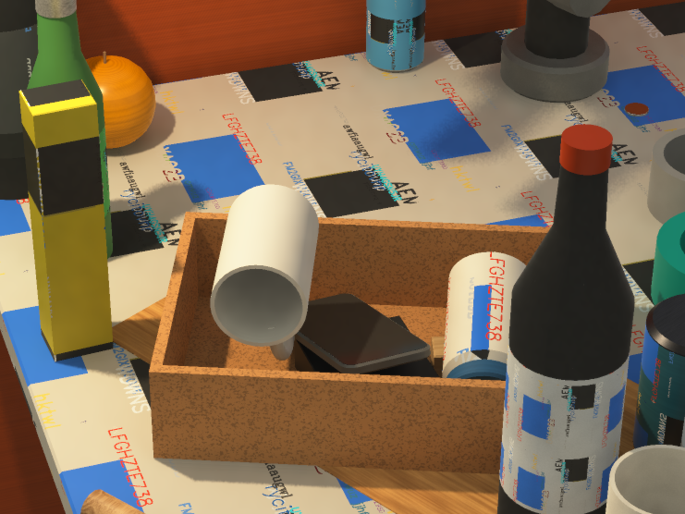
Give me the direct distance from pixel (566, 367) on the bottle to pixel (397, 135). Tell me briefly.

Straight-line distance, pixel (566, 367) on the bottle to pixel (397, 135): 0.58 metres.

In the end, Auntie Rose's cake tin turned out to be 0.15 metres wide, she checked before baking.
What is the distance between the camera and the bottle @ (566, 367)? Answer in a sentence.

Seen from the camera, the bottle @ (566, 367) lies at a depth of 1.3 metres.

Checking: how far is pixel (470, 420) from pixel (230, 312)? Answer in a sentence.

In the real scene, pixel (470, 420) and pixel (230, 312) are separated by 0.18 metres, point to point.

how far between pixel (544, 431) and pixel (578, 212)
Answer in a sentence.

Taking depth into account, pixel (544, 431) and pixel (578, 212) are 0.15 metres apart.

